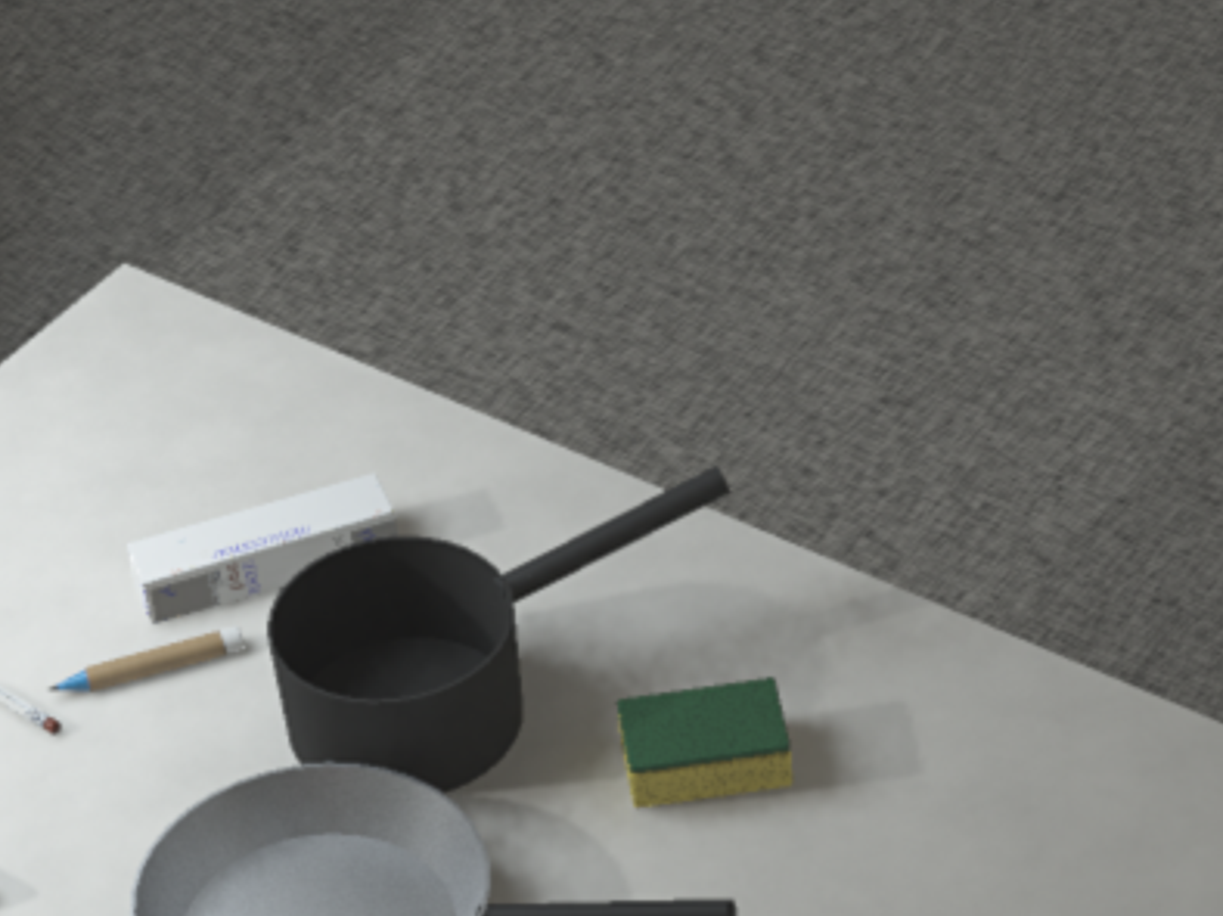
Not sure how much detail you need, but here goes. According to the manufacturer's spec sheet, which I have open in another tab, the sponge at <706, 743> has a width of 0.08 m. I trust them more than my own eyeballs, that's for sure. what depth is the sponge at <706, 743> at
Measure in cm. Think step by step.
True size = 8.0 cm (as stated)
Endpoints: (698, 690), (713, 795)
Apparent size = sqrt((713 - 698)**2 + (795 - 690)**2) = 106 px
Focal length ~ 4800 px
Distance from the camera = focal length * true size / apparent size = 4800 * 8.0 / 106 = 362.3 cm
